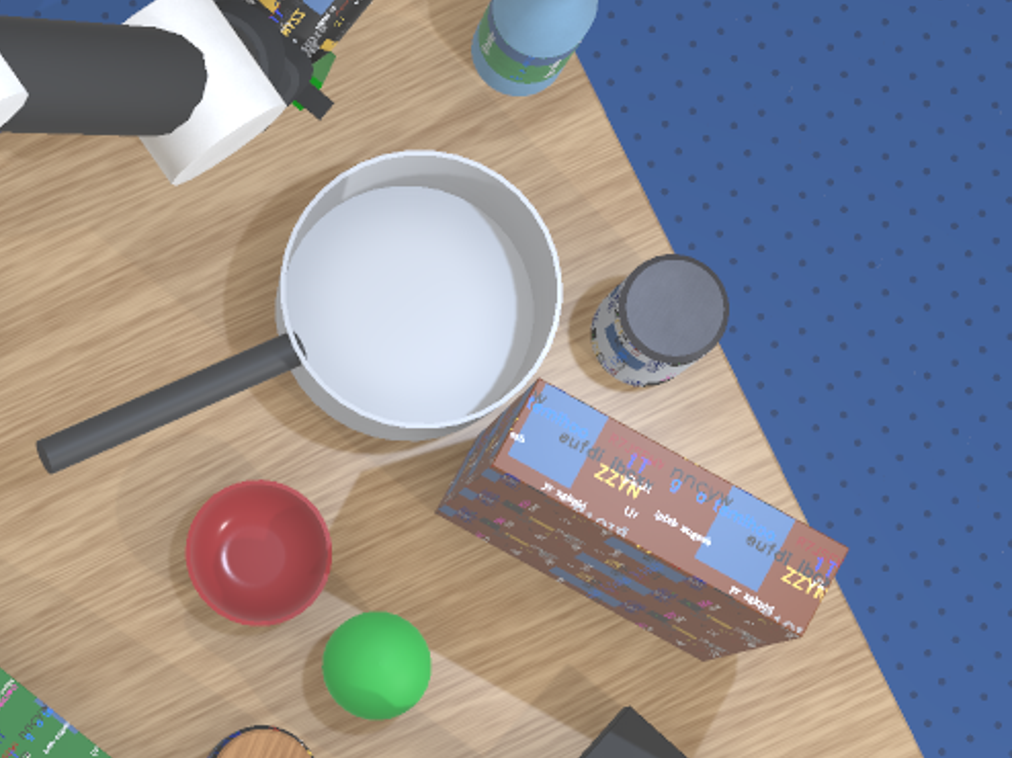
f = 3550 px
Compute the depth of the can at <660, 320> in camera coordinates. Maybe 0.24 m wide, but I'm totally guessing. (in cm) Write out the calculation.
Actual size ≈ 6.4 cm
Endpoints: (622, 281), (695, 361)
Size in the image = sqrt((695 - 622)^2 + (361 - 281)^2) = 108 px
Distance = focal length * actual size / size in the image = 3550 * 6.4 / 108 = 210.4 cm
